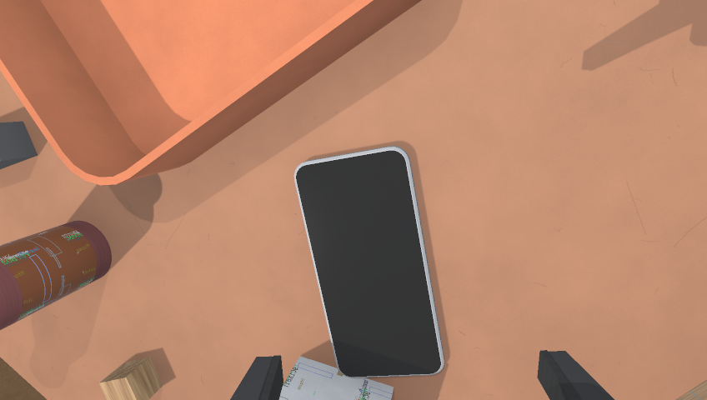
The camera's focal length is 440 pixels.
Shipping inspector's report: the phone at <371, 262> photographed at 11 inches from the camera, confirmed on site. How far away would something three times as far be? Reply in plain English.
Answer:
That comes to 33 inches.
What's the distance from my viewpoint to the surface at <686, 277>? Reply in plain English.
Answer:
The camera is 9.7 inches from the surface at <686, 277>.
